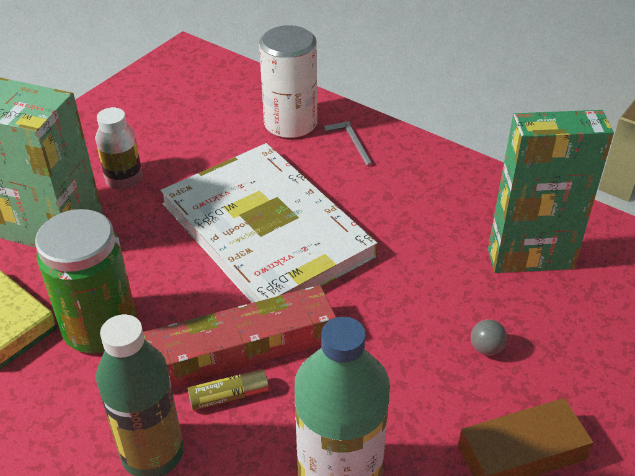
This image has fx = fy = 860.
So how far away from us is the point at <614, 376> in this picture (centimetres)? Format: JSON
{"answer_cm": 79.8}
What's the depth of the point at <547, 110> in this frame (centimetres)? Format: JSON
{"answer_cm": 240.7}
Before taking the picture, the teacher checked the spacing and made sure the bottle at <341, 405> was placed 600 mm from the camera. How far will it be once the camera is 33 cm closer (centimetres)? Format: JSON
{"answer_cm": 27}
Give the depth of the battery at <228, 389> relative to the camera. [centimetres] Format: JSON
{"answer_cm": 76.5}
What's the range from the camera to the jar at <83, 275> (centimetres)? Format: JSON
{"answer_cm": 74.1}
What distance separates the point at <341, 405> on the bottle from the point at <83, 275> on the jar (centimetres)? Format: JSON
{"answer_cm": 27.3}
